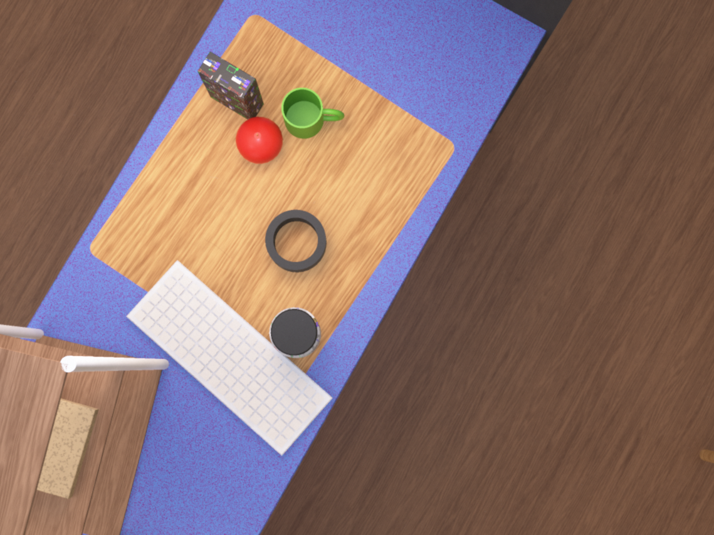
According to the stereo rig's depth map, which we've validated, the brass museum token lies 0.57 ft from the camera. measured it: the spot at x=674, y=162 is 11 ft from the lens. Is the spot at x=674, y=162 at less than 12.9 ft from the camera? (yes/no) Yes
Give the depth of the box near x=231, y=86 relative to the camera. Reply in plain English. That's 6.9 ft.
